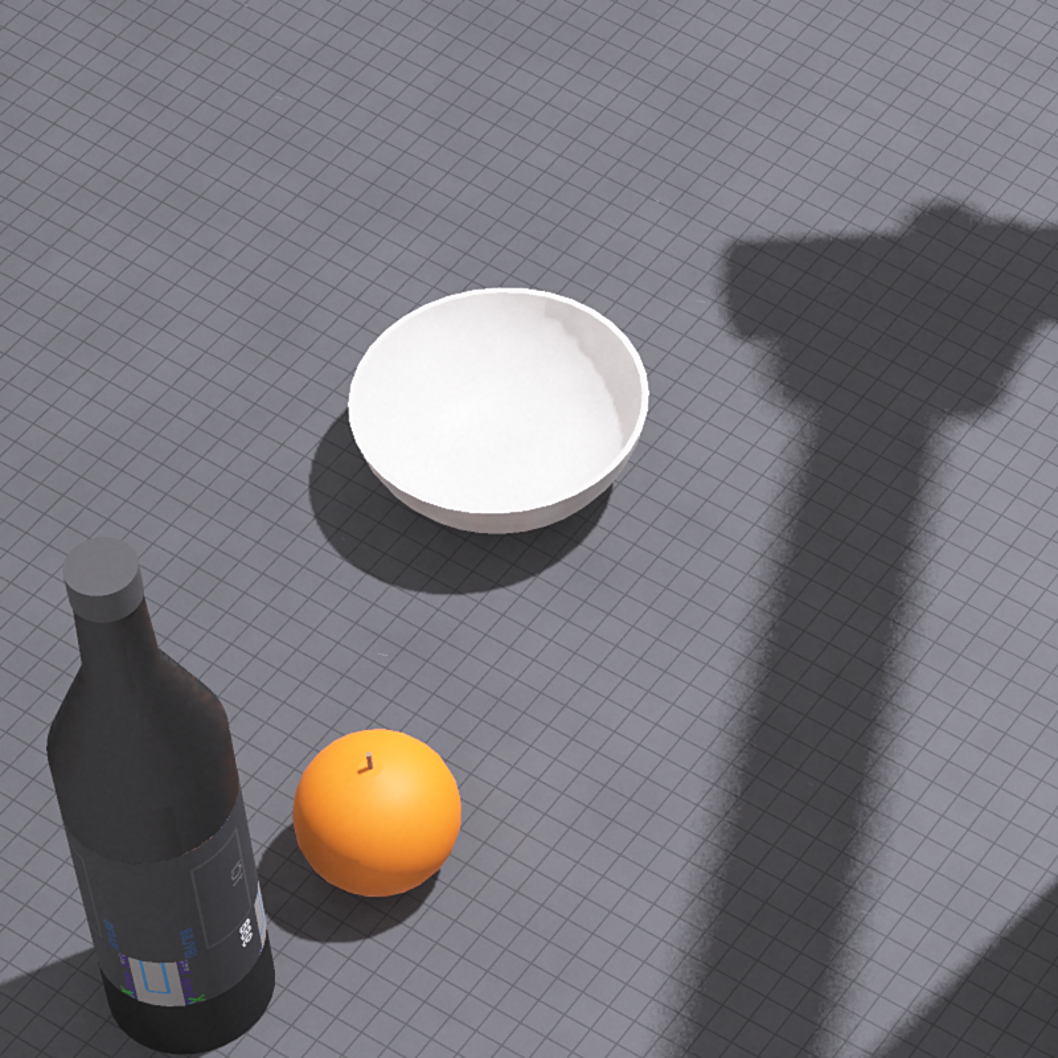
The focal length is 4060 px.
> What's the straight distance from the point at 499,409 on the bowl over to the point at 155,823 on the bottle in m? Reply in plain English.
Straight-line distance, the point at 499,409 on the bowl to the point at 155,823 on the bottle: 0.43 meters.
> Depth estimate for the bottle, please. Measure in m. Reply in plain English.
Relative to the camera, the bottle sits at a depth of 1.68 meters.
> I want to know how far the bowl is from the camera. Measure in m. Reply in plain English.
The bowl sits 2.05 meters from the camera.
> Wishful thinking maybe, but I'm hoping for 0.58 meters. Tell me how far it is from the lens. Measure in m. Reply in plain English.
The depth of the bowl is 2.05 meters.
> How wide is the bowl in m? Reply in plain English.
In reality, the bowl is 0.15 meters wide.
